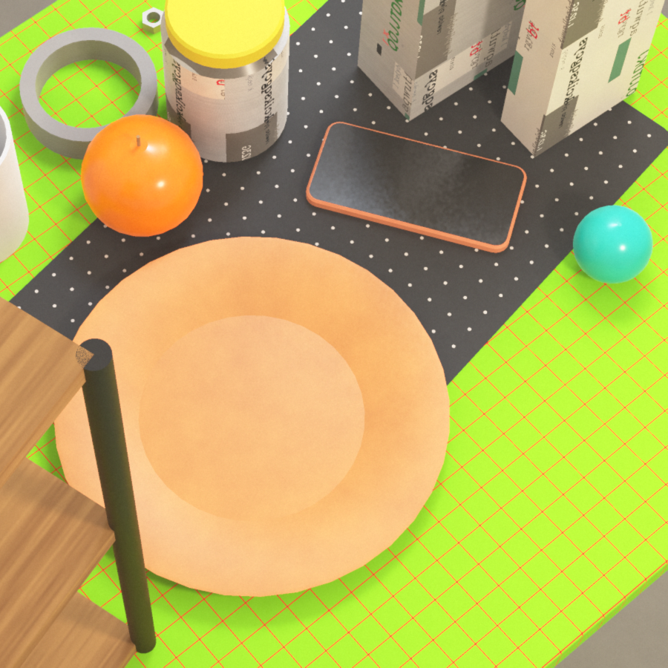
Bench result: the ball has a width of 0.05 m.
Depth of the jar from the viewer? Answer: approximately 1.17 m
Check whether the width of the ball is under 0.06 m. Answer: yes
